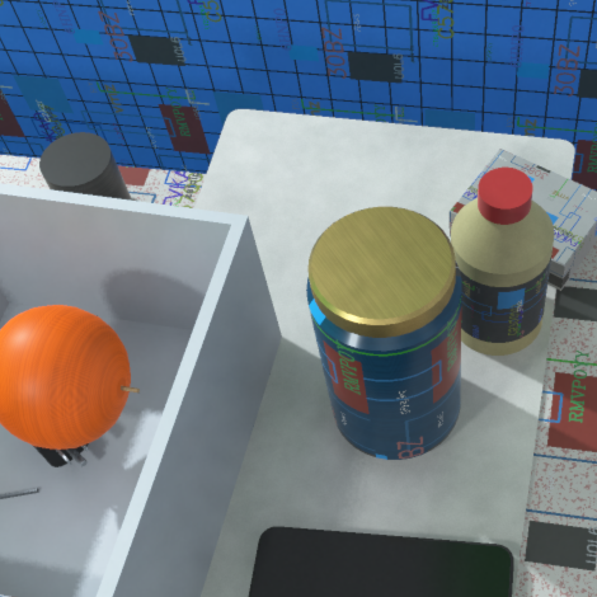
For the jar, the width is 8 centimetres.
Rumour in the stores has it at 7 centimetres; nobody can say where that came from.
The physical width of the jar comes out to 8 centimetres.
